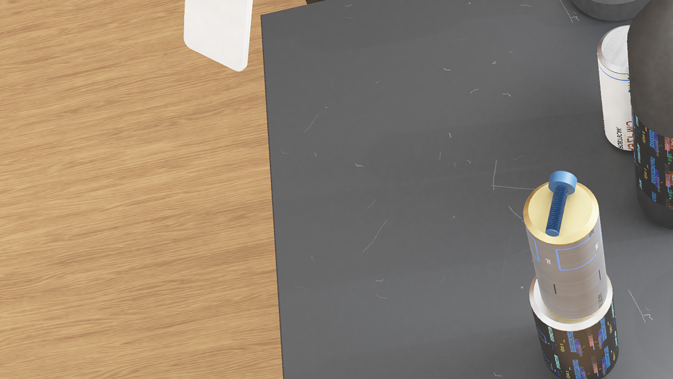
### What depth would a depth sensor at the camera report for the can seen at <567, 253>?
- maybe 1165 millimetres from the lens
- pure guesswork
Maybe 862 millimetres.

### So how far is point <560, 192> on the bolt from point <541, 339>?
Just about 209 millimetres.

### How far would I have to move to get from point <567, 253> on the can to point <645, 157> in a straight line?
That's roughly 216 millimetres.

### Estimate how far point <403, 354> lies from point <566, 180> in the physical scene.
322 millimetres

